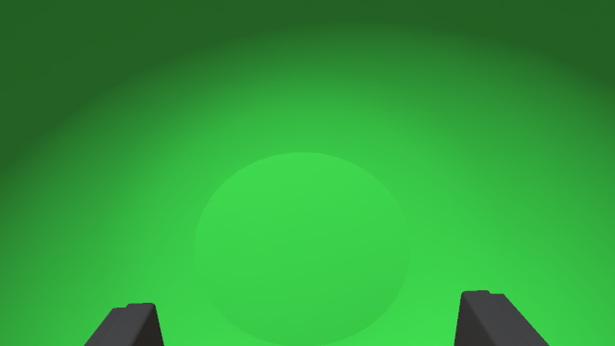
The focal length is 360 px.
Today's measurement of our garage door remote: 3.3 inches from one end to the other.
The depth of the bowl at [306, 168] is 4.7 inches.
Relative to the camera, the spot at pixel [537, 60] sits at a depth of 3.1 inches.
